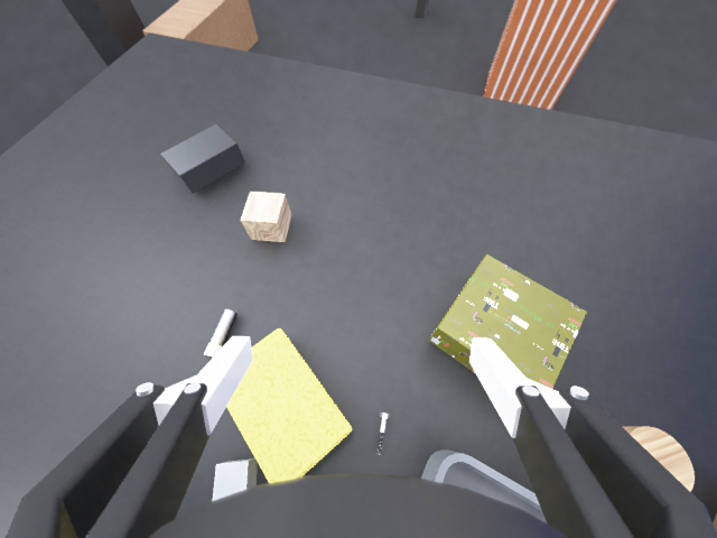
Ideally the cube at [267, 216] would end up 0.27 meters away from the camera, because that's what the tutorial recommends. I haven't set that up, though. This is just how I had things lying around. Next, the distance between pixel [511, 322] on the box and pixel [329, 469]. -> 0.213 meters
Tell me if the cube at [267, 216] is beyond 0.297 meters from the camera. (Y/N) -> Y
